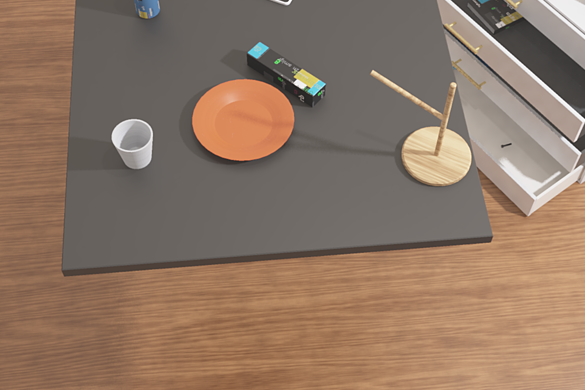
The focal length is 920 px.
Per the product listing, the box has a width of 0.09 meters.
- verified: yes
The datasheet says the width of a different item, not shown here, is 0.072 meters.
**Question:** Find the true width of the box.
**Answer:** 0.09 meters

